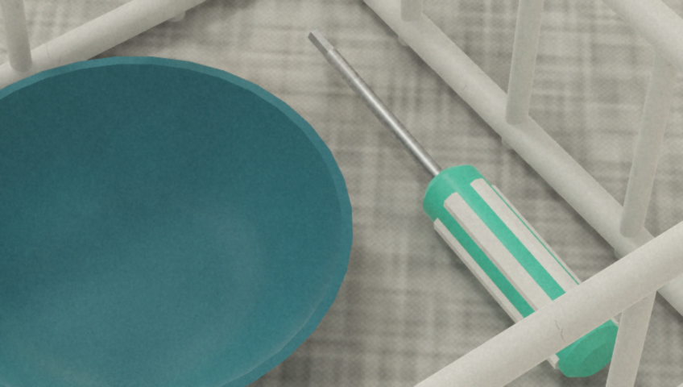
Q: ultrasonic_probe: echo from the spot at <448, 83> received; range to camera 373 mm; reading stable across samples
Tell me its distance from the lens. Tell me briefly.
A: 373 mm, going by the figure you gave.
